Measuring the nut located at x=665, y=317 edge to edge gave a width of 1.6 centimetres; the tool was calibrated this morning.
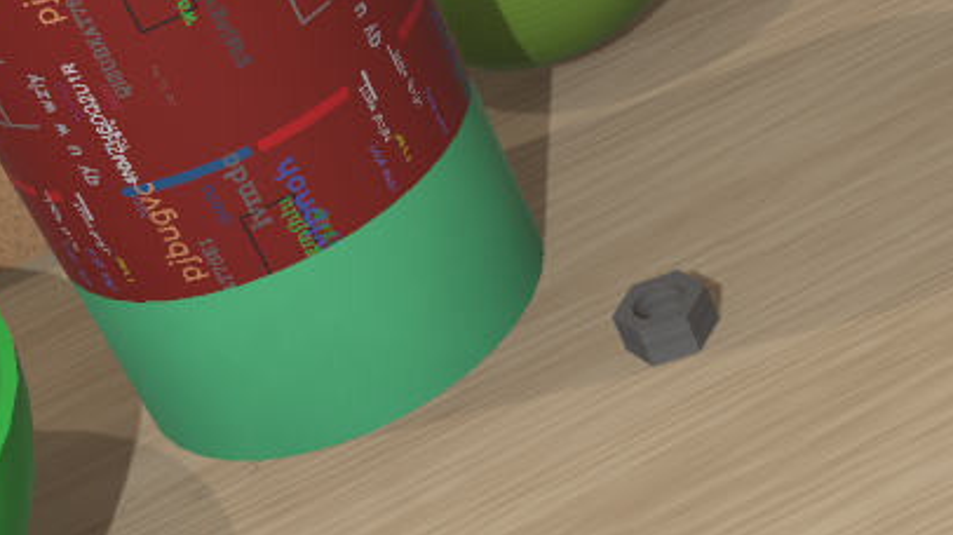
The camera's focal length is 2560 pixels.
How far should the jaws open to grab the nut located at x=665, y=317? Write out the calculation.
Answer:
Real size = 1.6 cm, as given
There's nothing to calculate: the width is 1.6 cm.
